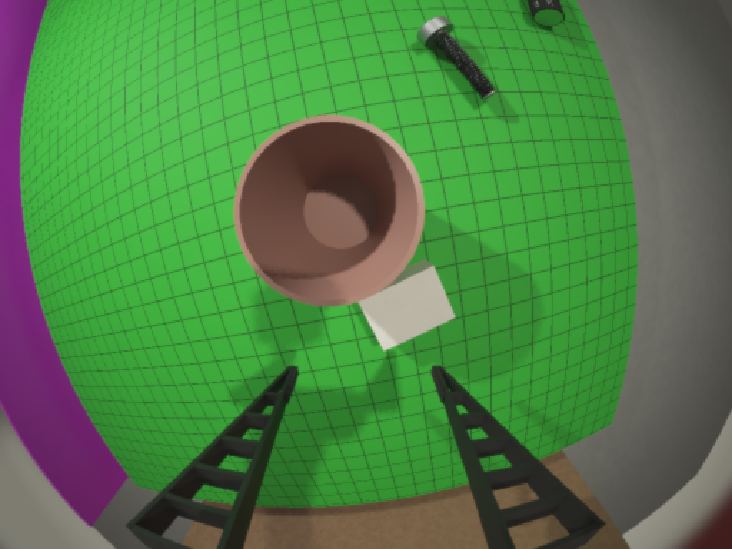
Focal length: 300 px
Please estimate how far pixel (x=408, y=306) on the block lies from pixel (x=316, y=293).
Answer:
81mm
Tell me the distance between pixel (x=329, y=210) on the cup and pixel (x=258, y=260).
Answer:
91mm
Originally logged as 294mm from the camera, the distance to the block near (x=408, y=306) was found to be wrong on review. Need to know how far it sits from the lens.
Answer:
202mm
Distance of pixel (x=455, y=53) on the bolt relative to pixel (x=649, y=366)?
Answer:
1918mm
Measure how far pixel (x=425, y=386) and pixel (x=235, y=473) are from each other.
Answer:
199mm
